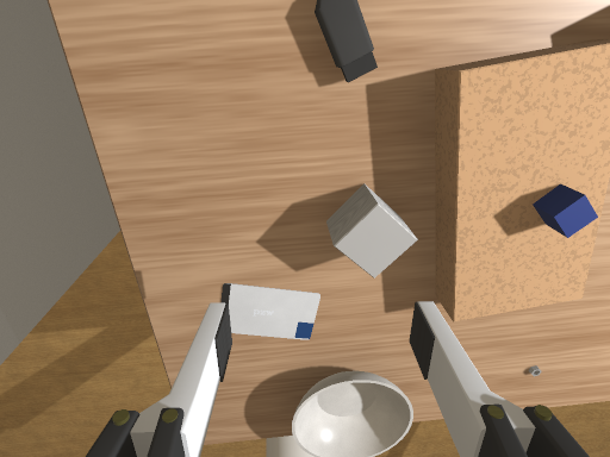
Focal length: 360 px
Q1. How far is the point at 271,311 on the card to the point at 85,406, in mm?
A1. My estimate is 1814 millimetres.

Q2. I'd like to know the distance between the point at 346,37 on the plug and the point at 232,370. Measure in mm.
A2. Just about 303 millimetres.

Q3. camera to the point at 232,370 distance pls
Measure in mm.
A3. Its depth is about 350 millimetres.

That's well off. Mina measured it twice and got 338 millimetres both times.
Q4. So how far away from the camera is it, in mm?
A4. The answer is 338 millimetres.

